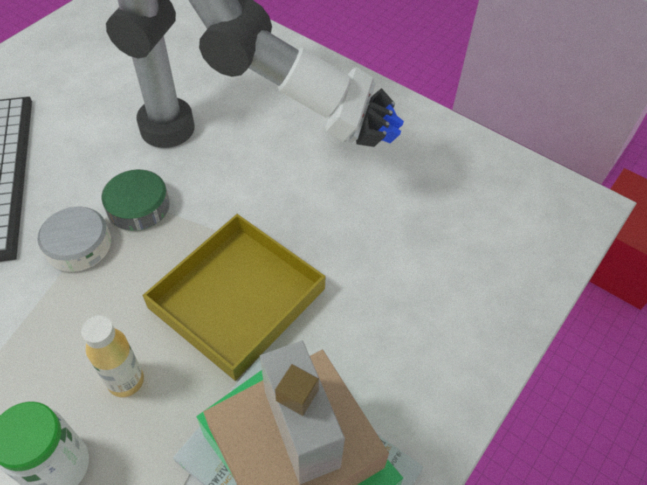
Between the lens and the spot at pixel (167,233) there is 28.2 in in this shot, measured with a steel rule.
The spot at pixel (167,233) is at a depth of 28.2 in.
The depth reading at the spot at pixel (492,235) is 28.6 in.
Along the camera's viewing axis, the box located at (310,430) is 16.7 in out.
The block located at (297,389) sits 16.4 in from the camera.
